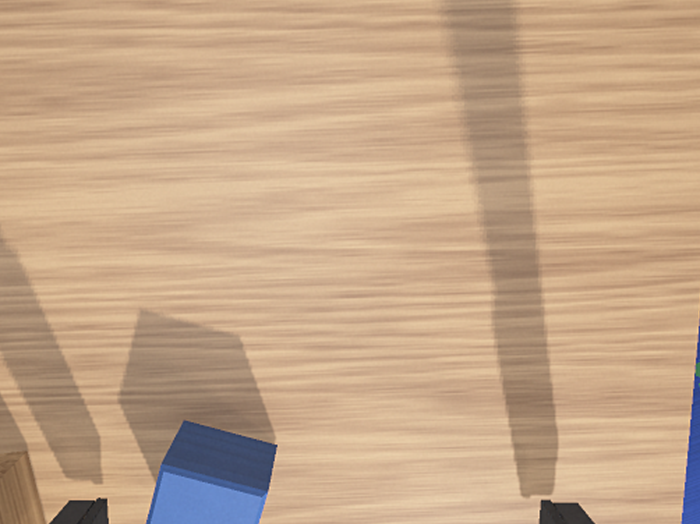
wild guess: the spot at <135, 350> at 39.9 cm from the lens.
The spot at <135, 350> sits 15.5 cm from the camera.
